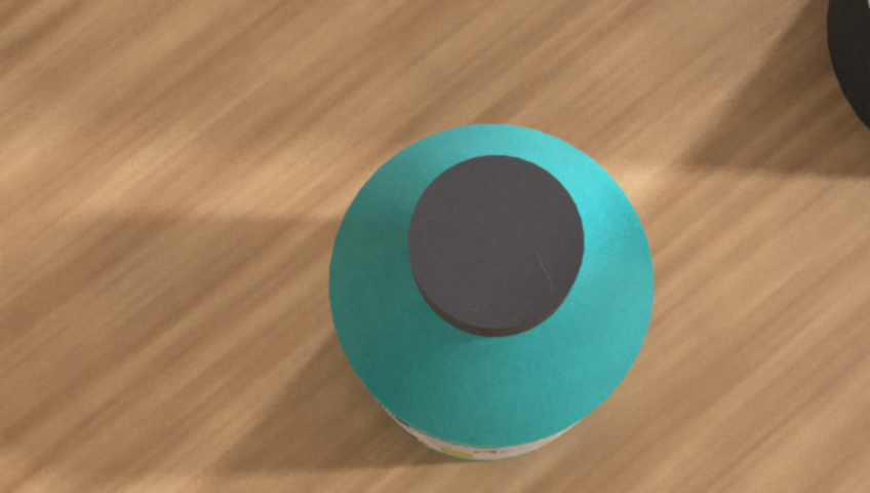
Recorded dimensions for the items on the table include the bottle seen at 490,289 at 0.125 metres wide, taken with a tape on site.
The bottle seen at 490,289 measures 0.125 metres across.
